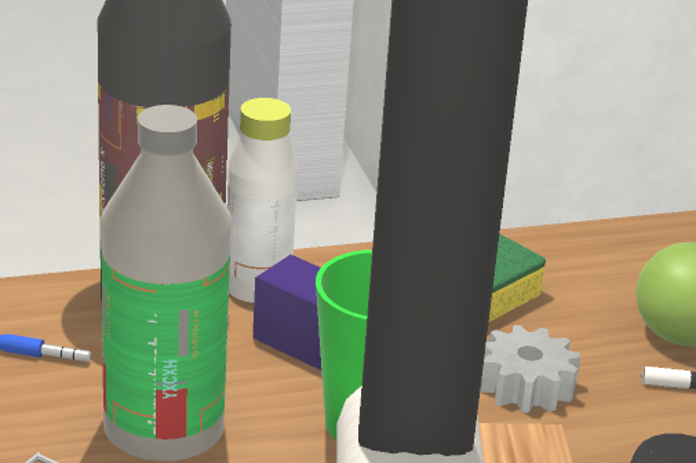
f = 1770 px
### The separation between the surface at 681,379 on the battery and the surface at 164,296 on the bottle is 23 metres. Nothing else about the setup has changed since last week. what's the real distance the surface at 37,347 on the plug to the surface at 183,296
0.159 metres

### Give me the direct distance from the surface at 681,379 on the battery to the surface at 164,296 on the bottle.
About 0.325 metres, going by the photo. Is 23 metres a typo?

